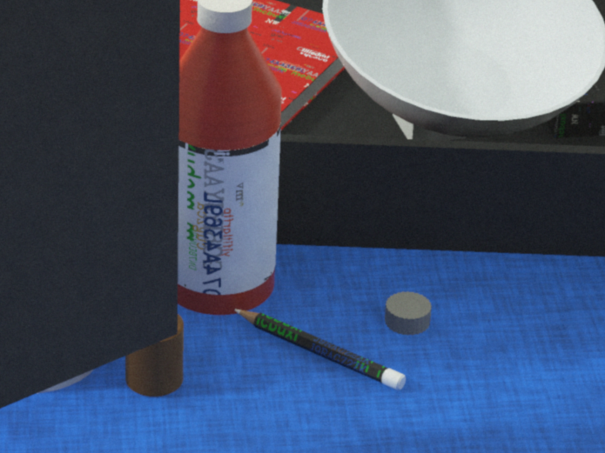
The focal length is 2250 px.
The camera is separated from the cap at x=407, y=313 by 1.3 meters.
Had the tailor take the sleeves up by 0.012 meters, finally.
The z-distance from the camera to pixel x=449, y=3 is 1.5 meters.
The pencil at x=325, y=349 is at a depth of 1.3 meters.
